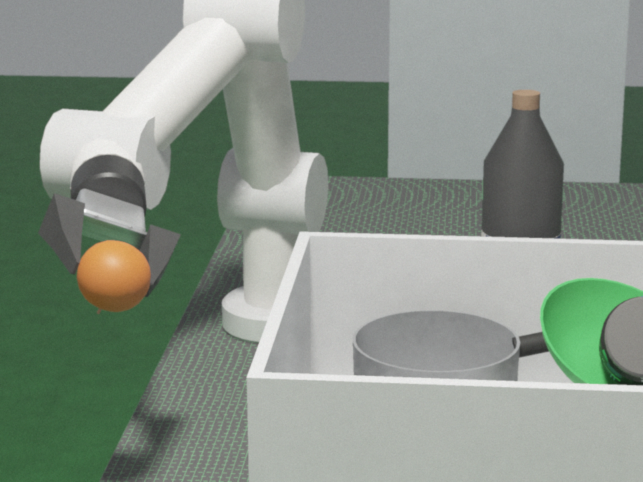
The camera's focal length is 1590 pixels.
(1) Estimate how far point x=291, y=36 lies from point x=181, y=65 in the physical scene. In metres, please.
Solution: 0.13m
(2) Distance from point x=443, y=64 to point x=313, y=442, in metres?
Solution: 2.32m
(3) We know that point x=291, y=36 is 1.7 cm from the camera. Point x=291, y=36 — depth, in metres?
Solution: About 1.7m, going by the photo. Is 1.7 cm a typo?
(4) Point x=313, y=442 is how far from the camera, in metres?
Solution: 1.35m
